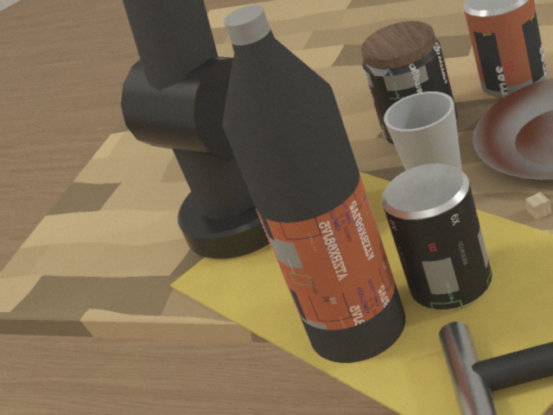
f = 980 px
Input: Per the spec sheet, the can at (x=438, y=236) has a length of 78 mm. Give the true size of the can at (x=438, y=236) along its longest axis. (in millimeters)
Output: 78 mm
